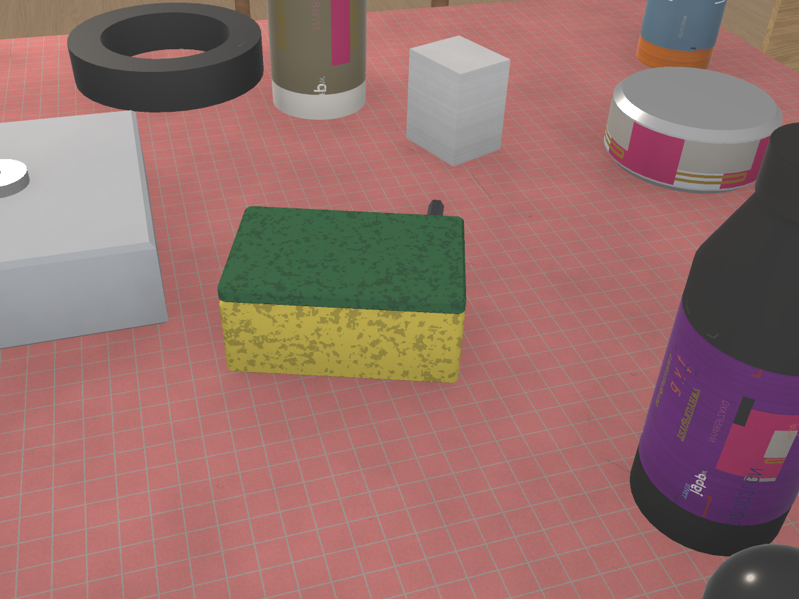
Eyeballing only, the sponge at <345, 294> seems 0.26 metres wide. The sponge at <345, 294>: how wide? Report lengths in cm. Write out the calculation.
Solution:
Depth ≈ 28.9 cm
Endpoints: (217, 287), (465, 300)
Size in the image = √((465 - 217)² + (300 - 287)²) = 248 px
Focal length ≈ 850 px
Real size = depth · size in the image / focal length = 28.9 · 248 / 850 = 8.4 cm
